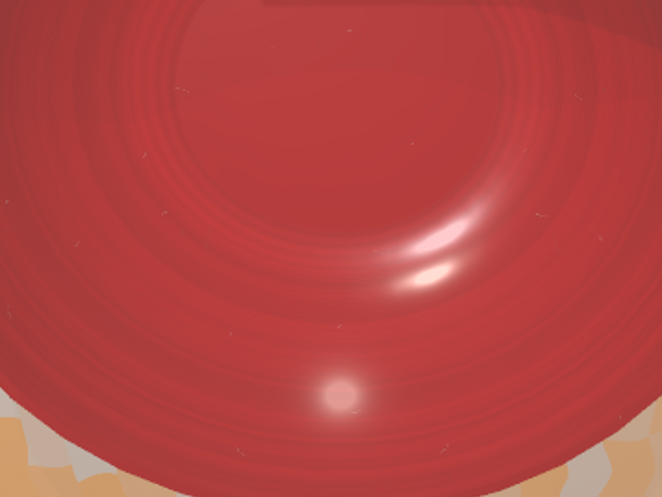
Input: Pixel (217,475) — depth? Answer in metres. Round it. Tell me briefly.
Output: Roughly 0.27 m.
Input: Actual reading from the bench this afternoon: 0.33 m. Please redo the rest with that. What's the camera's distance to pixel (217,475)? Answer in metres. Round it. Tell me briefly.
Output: 0.33 m from the camera.
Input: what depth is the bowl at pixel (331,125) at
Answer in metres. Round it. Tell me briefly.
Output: 0.33 m.
